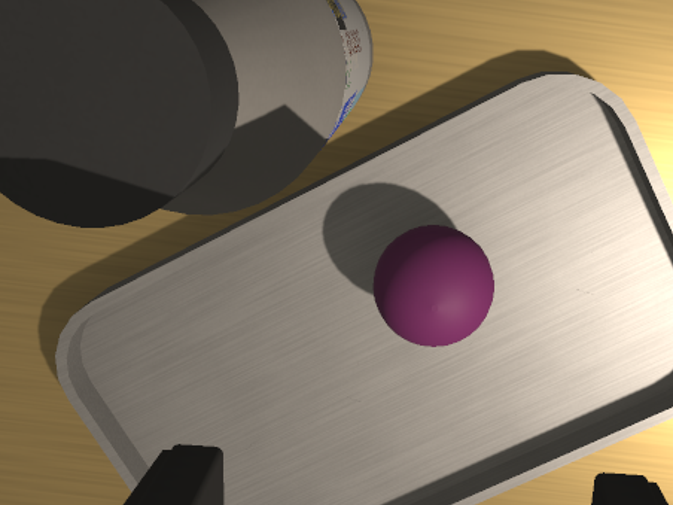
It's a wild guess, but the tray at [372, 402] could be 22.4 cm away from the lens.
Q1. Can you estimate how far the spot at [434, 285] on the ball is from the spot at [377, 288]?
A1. ~1.9 cm

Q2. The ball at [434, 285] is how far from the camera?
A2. ~19.6 cm

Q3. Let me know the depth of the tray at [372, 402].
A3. ~24.7 cm

